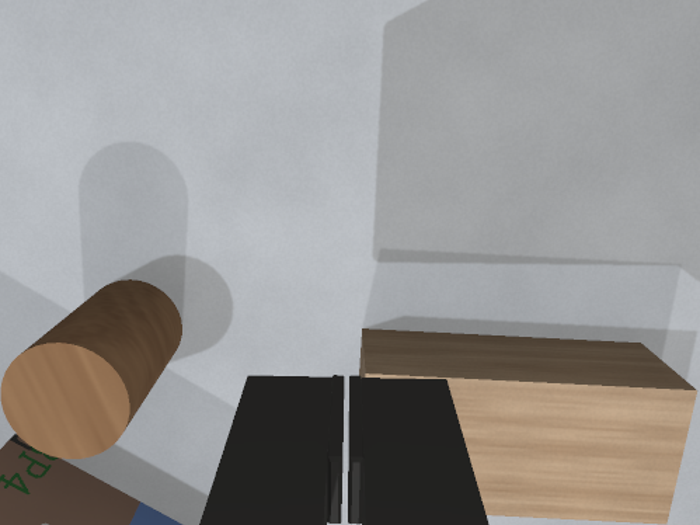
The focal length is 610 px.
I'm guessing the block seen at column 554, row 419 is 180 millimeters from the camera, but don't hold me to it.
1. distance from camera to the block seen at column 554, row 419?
146 millimeters
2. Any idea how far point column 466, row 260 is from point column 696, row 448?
90 millimeters
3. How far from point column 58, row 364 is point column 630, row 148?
144 millimeters
